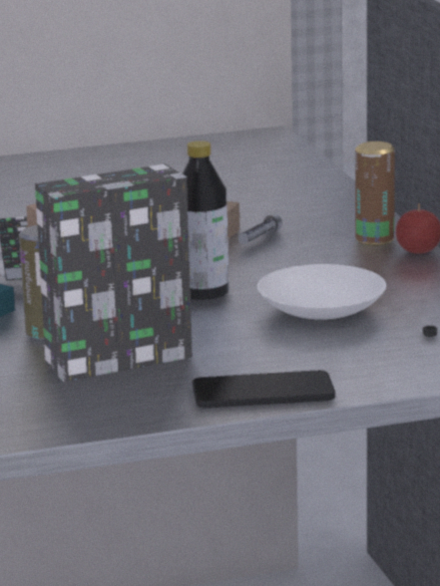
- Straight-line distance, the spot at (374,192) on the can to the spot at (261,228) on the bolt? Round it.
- They're about 17 cm apart.
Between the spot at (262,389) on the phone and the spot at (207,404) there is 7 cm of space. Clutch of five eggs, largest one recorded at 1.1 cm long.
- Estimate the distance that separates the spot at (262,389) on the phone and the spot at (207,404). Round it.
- 7 cm, going by the figure you gave.
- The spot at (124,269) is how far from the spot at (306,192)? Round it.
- Straight line: 72 cm.
